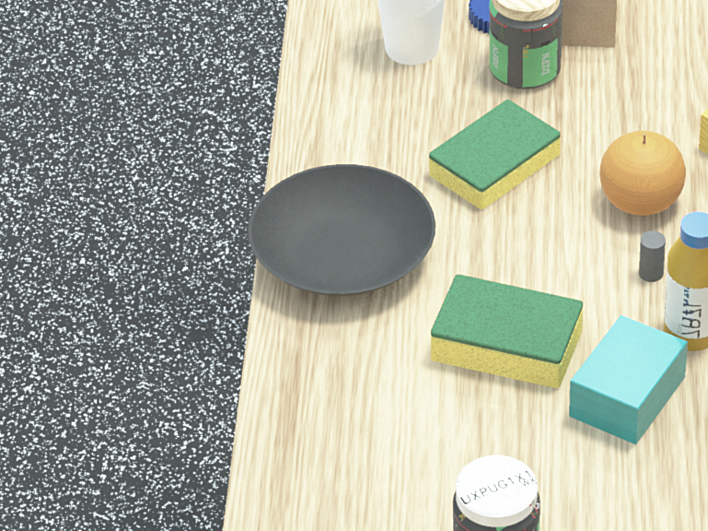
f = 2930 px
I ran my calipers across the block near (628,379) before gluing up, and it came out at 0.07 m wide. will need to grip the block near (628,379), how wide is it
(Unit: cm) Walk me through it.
Physical size ≈ 7.0 cm (from the question)
Answer: 7.0 cm
